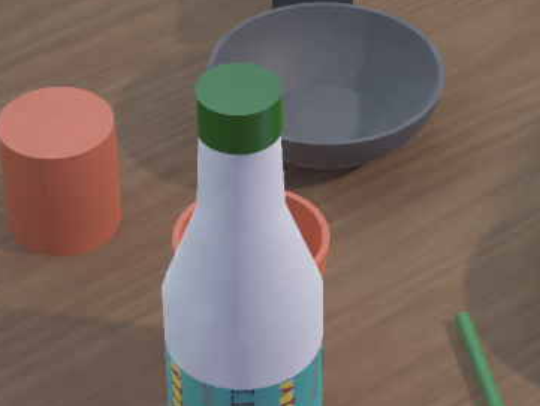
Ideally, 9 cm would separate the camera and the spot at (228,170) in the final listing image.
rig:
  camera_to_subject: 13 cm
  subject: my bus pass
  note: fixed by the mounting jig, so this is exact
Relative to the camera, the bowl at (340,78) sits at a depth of 104 cm.
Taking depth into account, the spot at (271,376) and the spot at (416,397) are 17 cm apart.
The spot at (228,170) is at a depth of 67 cm.
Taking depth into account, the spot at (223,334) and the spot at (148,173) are 30 cm apart.
